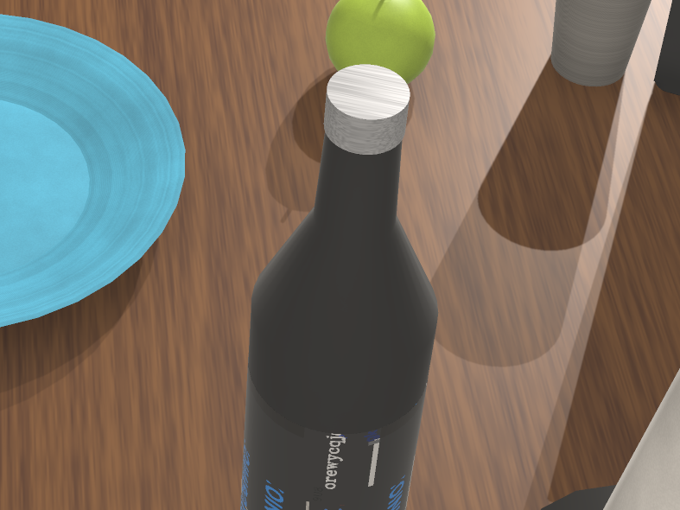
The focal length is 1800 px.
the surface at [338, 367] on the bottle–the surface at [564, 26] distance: 456 mm
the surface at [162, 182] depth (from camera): 1007 mm
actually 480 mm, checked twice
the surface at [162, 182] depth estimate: 480 mm
